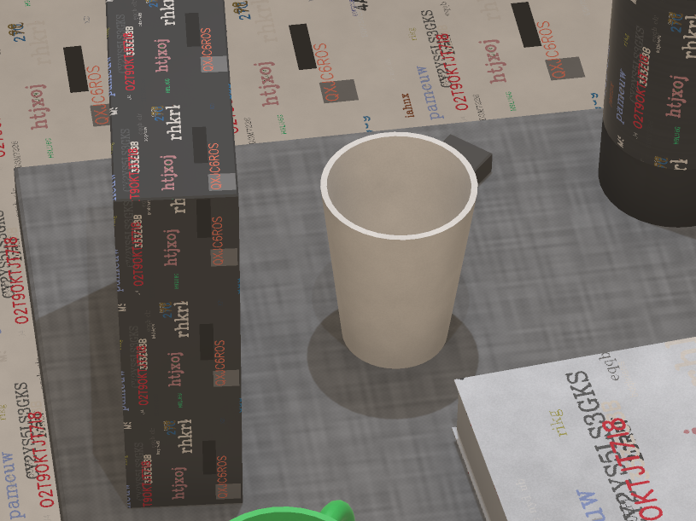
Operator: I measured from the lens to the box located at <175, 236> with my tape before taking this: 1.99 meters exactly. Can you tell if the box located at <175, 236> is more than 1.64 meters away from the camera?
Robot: Yep.
